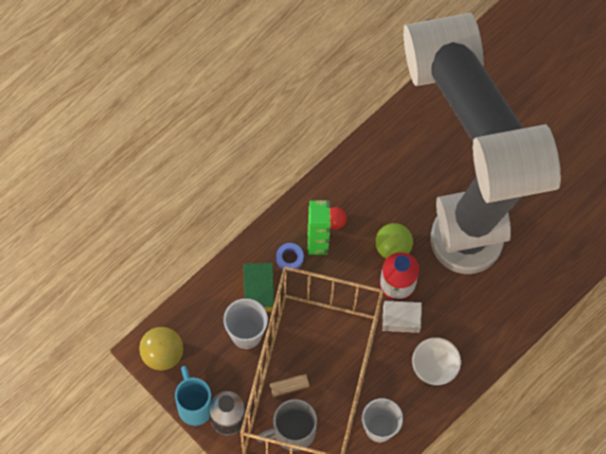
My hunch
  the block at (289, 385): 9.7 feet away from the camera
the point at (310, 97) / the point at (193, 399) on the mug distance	4.2 feet
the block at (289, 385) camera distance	11.9 feet
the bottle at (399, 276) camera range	11.7 feet
